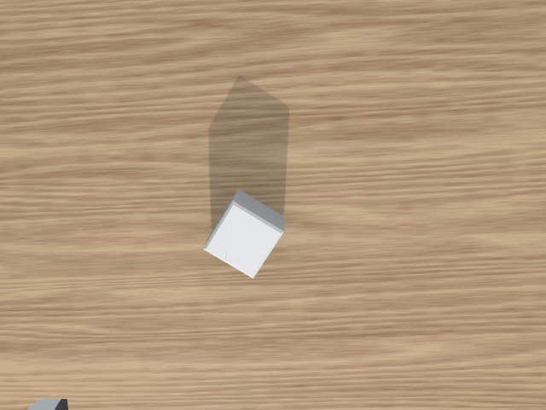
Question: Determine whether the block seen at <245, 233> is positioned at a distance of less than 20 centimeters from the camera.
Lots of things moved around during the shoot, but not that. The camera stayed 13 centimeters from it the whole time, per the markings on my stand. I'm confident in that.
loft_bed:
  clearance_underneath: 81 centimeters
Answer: yes

